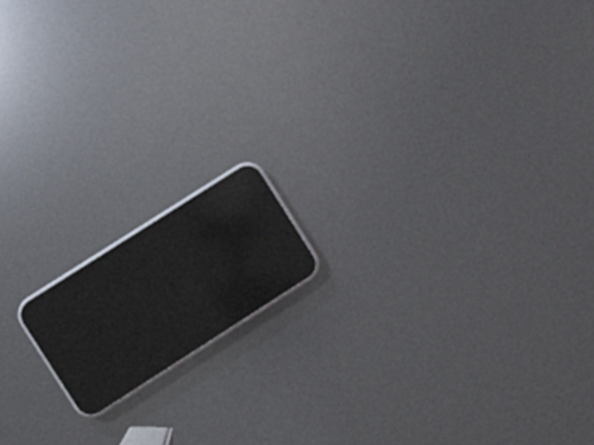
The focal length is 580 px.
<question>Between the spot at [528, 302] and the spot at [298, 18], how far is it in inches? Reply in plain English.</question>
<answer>7.5 in or so.</answer>
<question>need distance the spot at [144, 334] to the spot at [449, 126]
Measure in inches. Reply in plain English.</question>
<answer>Roughly 7.5 in.</answer>
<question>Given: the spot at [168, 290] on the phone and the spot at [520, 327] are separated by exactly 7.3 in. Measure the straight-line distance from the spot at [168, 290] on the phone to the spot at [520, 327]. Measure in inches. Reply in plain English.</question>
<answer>7.3 in</answer>
